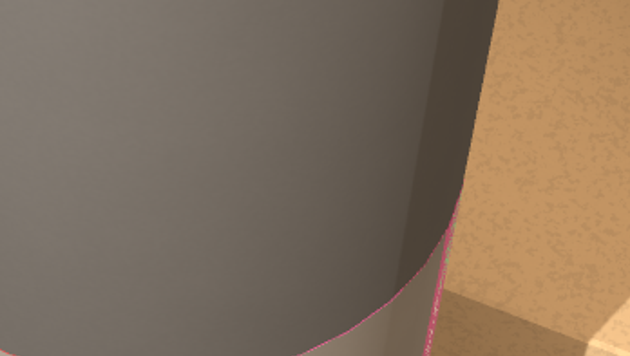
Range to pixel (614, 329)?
I'd say 41.3 cm.
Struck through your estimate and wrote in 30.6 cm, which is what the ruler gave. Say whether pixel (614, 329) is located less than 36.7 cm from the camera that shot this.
yep
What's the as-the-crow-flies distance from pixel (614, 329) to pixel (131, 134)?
12.4 cm
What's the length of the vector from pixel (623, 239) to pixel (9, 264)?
It comes to 12.2 cm.
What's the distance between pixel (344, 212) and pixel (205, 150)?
It comes to 1.9 cm.
